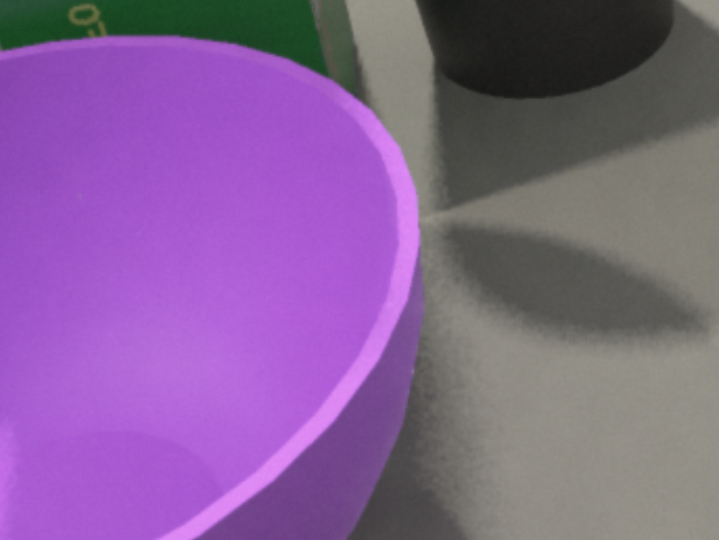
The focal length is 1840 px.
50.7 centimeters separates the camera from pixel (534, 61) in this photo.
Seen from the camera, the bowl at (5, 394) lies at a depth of 44.5 centimeters.
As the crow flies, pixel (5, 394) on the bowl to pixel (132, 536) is 6.1 centimeters.
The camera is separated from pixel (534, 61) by 50.7 centimeters.
